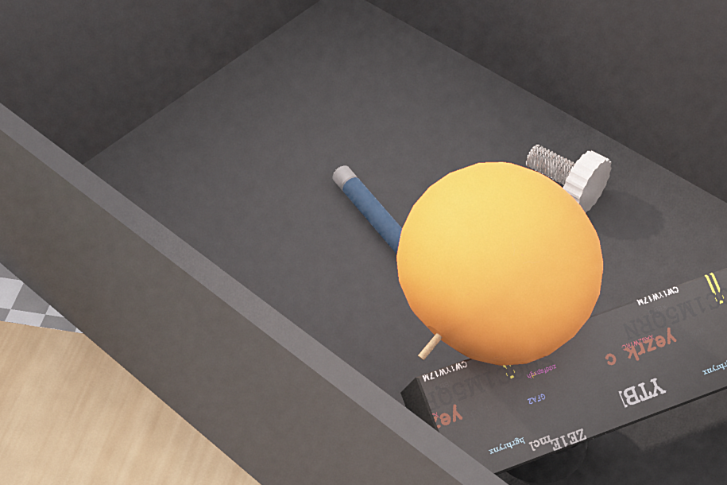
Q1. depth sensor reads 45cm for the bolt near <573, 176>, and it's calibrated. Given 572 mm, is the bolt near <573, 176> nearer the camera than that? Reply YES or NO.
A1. YES.

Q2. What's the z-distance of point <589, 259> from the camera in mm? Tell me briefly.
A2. Relative to the camera, point <589, 259> sits at a depth of 326 mm.

